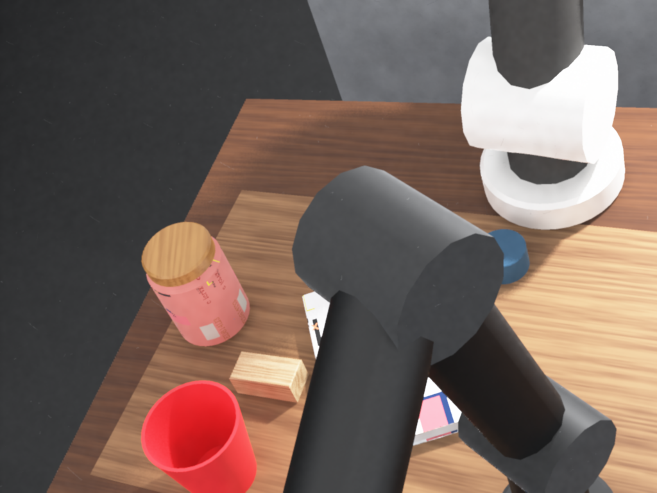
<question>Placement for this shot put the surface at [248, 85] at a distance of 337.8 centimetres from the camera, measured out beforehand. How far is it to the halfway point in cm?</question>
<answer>That comes to 168.9 centimetres.</answer>
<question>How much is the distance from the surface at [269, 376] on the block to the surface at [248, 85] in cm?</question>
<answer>Straight line: 223.5 centimetres.</answer>
